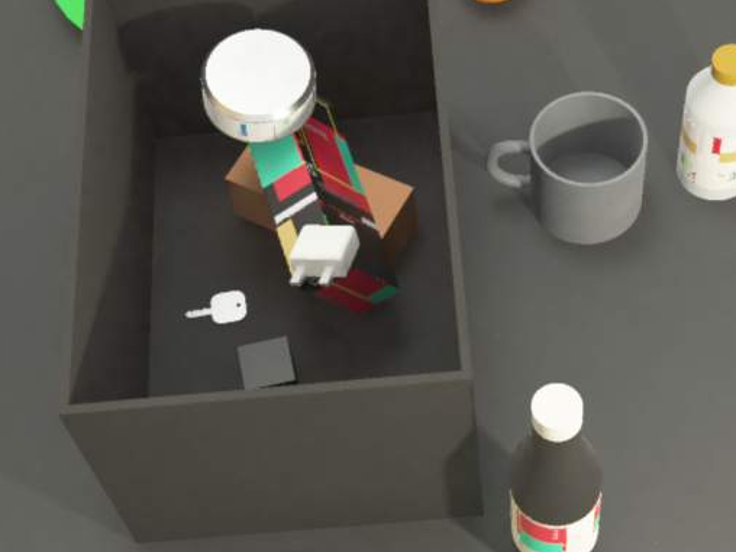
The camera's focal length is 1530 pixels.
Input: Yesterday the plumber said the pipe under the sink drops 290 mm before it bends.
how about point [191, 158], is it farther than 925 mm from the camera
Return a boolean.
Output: True
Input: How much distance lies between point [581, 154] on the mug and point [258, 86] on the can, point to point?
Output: 305 mm.
